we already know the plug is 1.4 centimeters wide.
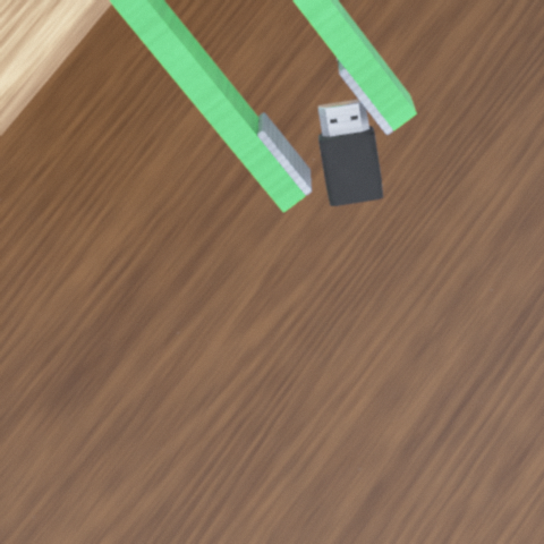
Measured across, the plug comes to 1.4 centimeters.
